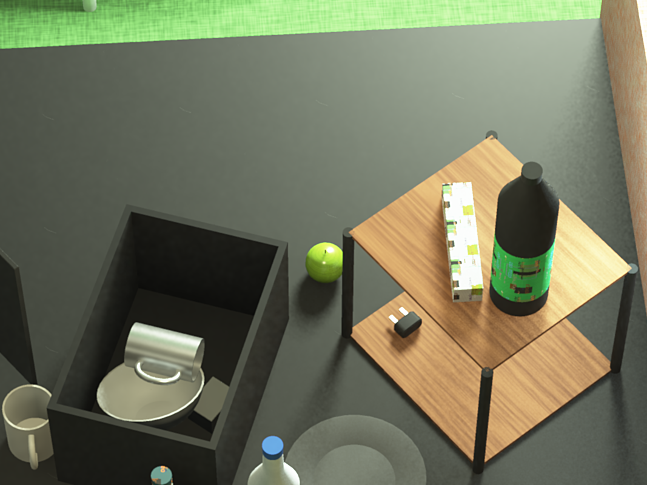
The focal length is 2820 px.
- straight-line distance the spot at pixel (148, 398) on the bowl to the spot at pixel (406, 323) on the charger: 43 cm
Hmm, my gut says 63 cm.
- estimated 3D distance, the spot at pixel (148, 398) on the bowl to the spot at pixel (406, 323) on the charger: 43 cm
